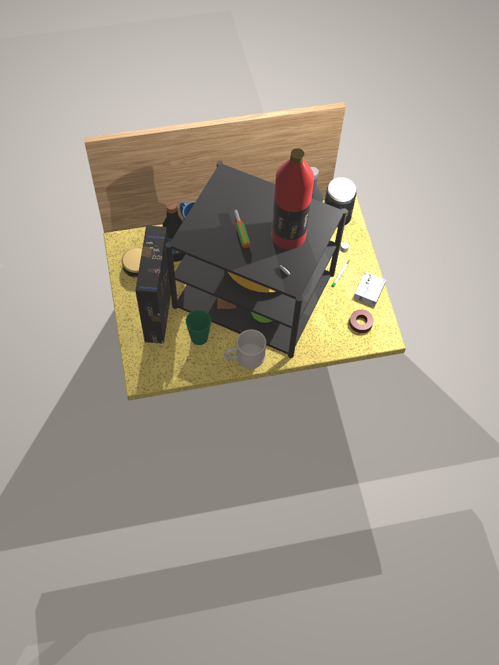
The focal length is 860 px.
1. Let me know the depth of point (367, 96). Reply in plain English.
12.8 feet, roughly.
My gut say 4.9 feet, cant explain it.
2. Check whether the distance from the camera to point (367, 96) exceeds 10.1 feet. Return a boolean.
true
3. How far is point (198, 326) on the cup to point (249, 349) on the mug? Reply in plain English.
Approximately 0.5 feet.
